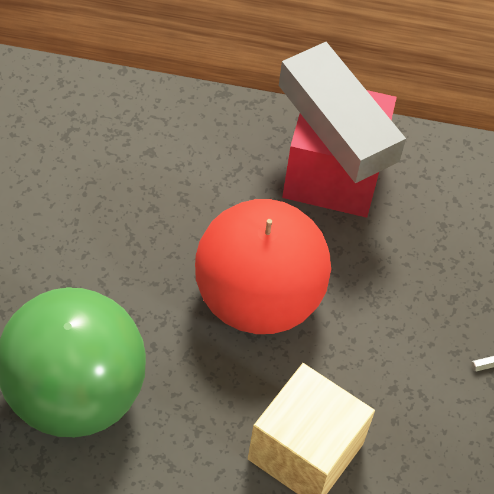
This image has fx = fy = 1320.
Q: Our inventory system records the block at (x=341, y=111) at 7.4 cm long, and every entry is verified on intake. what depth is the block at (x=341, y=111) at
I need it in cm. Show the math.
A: Real span ≈ 7.4 cm, as given
Edge pixels: (297, 54), (386, 168)
Apparent span = √((386 − 297)² + (168 − 54)²) = 145 px
Depth = focal length × real span ÷ apparent span = 1320 × 7.4 ÷ 145 = 67.4 cm
